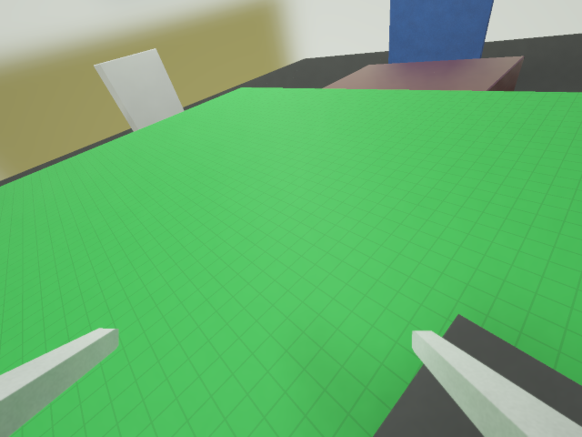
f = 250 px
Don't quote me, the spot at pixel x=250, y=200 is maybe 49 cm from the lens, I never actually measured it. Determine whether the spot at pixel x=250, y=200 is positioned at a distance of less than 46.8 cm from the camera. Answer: yes
